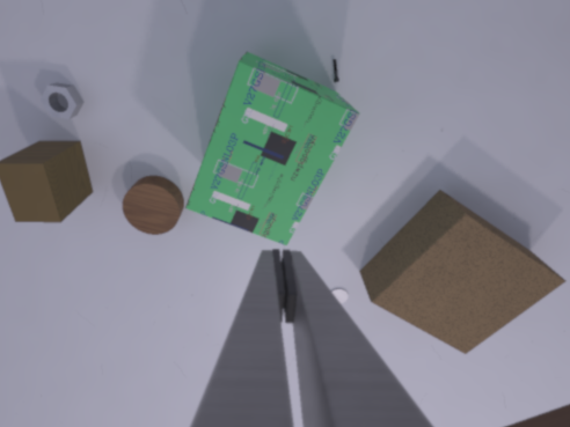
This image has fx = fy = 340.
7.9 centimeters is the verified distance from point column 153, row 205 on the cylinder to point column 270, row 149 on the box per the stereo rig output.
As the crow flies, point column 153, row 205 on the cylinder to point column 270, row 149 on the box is 7.9 centimeters.
